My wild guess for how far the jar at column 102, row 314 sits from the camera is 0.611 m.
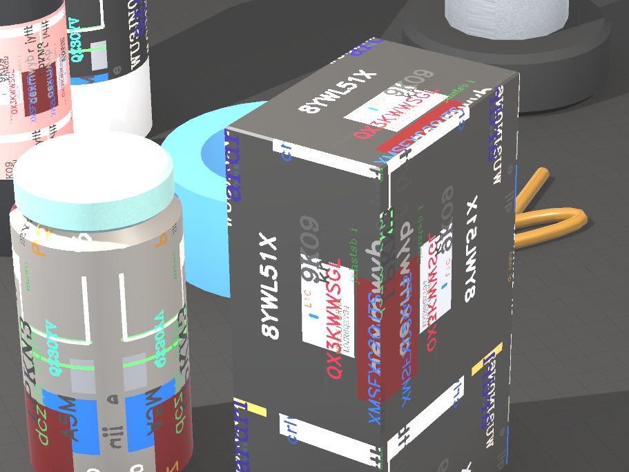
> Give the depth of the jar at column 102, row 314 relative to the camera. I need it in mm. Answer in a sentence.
Its depth is about 806 mm.
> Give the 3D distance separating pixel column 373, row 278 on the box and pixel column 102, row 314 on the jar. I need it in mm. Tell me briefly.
Straight line: 117 mm.
